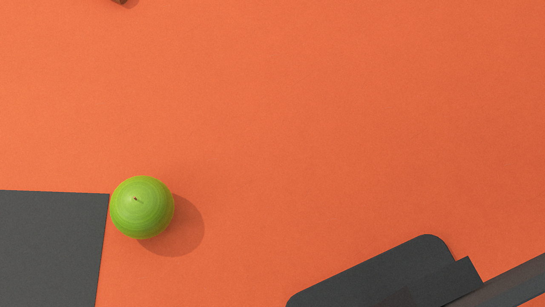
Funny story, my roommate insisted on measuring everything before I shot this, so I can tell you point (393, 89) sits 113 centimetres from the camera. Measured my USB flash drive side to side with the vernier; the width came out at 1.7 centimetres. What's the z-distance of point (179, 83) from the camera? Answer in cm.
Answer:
113
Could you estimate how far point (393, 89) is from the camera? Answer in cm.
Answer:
113
